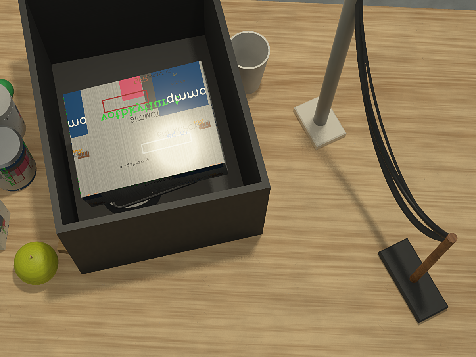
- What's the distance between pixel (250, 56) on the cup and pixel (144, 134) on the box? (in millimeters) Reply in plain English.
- Close to 305 millimetres.
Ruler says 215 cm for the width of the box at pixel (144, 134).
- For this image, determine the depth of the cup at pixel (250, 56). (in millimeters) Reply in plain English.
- Close to 1382 millimetres.
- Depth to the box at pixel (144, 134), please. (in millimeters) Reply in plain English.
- 1168 millimetres or so.
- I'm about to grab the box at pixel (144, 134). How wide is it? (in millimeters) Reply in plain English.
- Roughly 215 millimetres. The 215 cm figure must have the wrong number or unit.
